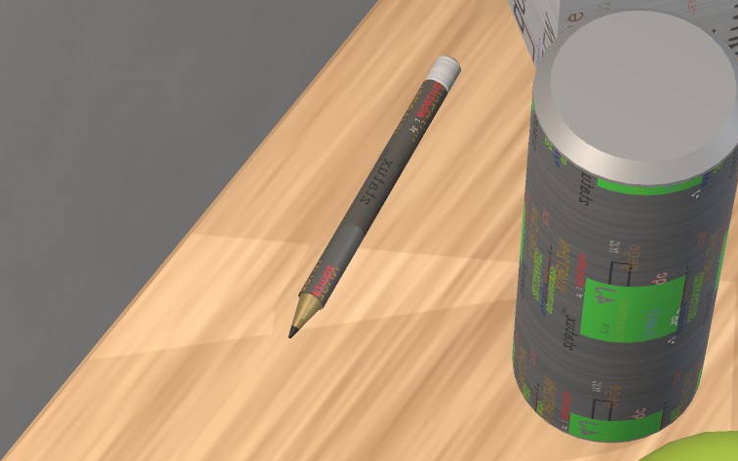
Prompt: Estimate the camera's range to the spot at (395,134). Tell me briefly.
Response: About 0.848 meters from the camera.

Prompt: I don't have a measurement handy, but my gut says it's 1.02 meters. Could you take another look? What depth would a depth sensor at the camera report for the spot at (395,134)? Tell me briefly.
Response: Somewhere near 0.848 meters.

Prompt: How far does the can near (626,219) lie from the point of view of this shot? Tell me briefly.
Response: 0.703 meters from the camera.

